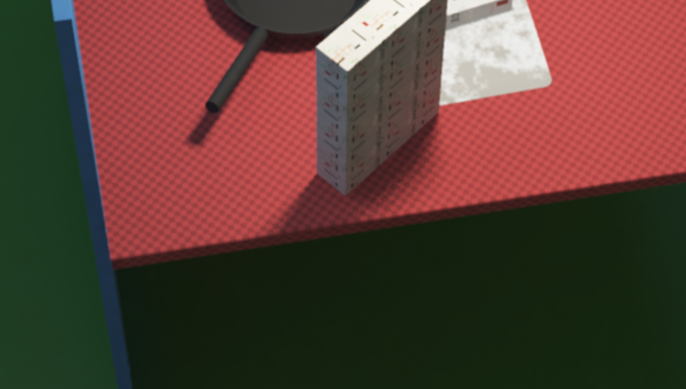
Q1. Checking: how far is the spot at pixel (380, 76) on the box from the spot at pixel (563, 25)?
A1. 0.43 m

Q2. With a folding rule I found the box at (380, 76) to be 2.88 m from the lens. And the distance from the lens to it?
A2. 2.88 m

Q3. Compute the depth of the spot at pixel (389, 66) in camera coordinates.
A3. 2.88 m

